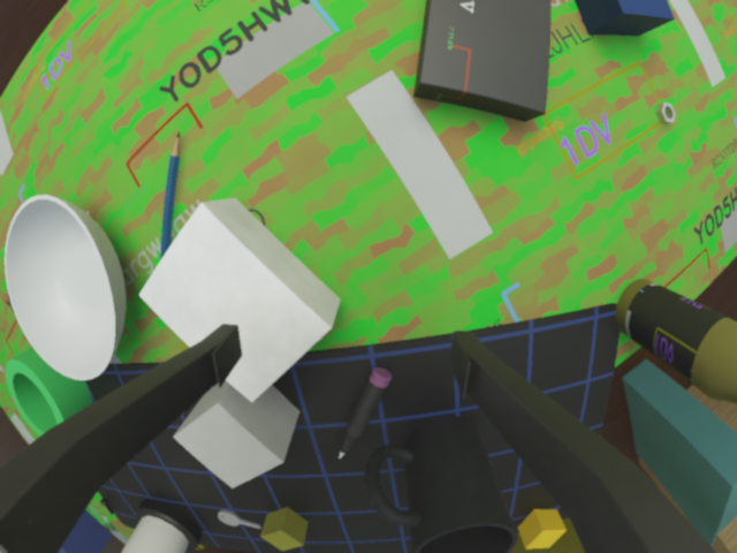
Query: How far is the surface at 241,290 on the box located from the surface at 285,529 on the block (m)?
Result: 0.251 m.
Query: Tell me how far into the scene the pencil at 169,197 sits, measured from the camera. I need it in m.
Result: 0.214 m.
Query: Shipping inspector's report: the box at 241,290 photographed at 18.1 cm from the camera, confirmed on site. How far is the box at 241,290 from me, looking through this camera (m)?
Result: 0.181 m.
